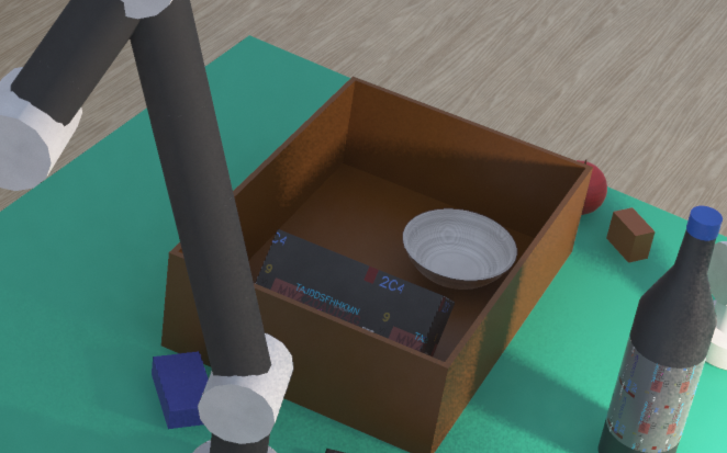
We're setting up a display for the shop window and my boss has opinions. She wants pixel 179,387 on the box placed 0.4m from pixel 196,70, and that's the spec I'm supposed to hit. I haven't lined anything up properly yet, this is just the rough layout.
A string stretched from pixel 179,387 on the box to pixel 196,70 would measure 0.44m.
